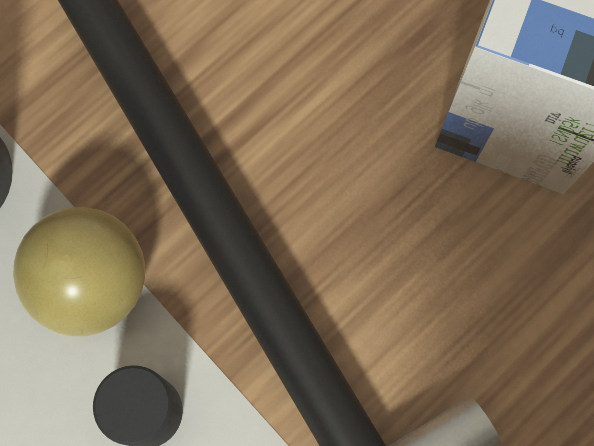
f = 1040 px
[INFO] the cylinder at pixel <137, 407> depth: 42.9 centimetres.
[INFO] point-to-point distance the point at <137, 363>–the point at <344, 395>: 9.8 centimetres.
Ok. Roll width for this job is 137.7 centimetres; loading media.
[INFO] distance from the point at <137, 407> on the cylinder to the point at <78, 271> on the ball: 6.1 centimetres.
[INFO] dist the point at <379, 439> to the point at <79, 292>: 14.2 centimetres.
